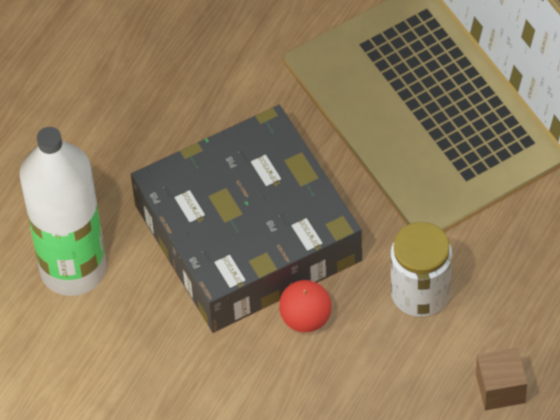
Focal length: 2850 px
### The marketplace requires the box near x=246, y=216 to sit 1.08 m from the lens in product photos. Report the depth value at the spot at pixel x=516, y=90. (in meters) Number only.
3.83

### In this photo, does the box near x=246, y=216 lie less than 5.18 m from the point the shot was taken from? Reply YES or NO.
YES

